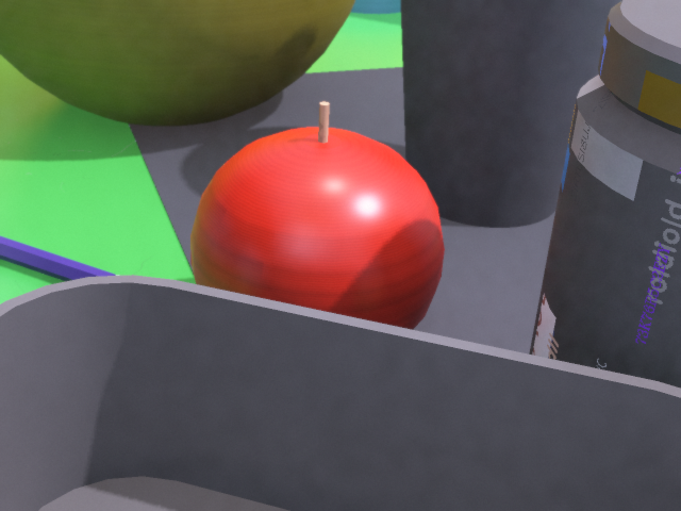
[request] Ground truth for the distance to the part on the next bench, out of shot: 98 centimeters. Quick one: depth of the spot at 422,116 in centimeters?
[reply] 33.5
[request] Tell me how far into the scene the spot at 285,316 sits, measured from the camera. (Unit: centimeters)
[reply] 18.8
